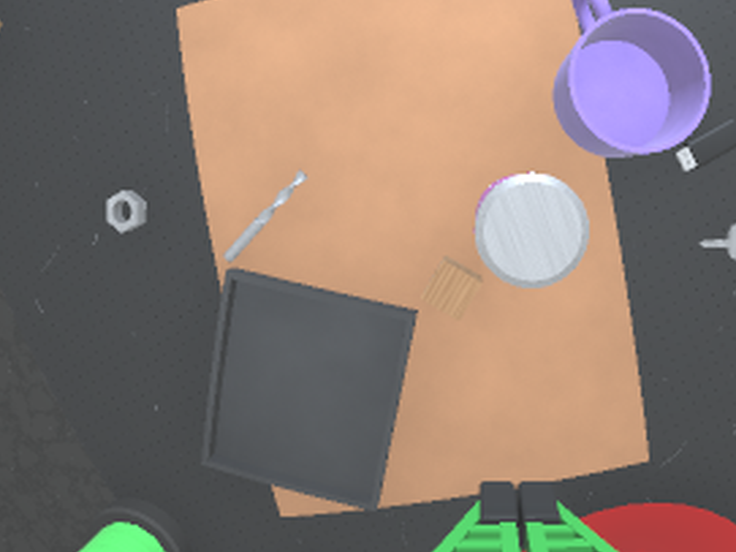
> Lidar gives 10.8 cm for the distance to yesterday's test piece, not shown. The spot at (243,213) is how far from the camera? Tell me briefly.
45.2 cm or so.
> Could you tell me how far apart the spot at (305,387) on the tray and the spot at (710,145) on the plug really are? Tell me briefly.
Roughly 32 cm.
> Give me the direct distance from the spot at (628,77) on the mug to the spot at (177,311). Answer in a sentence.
I'd say 35.2 cm.
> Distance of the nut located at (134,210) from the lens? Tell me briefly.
45.3 cm from the camera.
